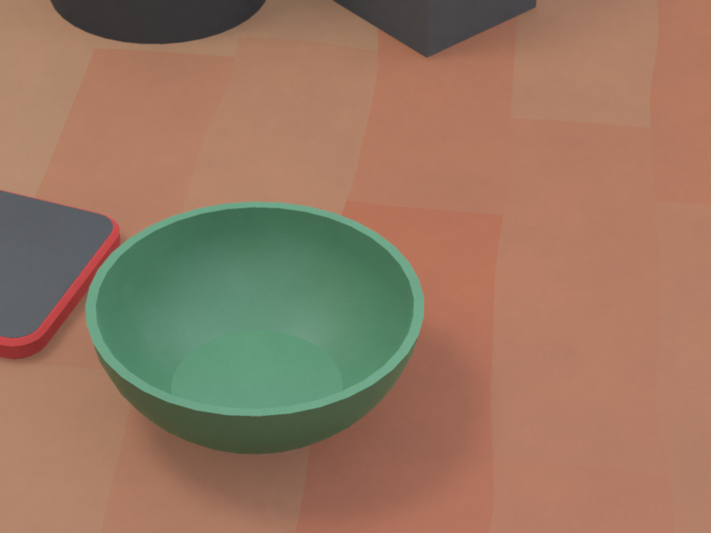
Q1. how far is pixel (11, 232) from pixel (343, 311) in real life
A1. That's roughly 0.117 m.

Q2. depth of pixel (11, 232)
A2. 0.651 m, roughly.

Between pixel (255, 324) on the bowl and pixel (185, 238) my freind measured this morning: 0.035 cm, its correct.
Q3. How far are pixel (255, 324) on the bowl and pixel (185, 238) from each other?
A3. That 0.035 cm doesn't fit this picture. I'd estimate 0.035 m.

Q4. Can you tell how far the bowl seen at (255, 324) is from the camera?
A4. 0.621 m from the camera.

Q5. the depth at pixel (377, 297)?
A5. Approximately 0.606 m.

